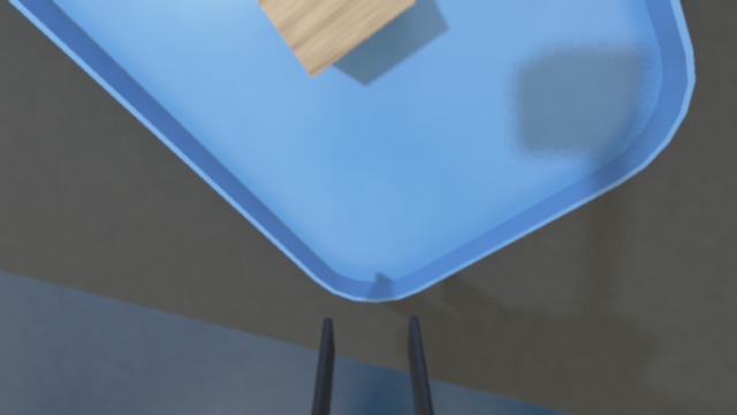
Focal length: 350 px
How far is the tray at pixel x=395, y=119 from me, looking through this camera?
15.2 cm

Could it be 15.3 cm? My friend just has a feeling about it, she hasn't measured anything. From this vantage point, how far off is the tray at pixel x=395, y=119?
15.2 cm

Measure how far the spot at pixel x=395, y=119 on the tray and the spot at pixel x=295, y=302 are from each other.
12.4 cm

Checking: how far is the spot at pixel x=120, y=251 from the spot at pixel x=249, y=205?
8.7 cm

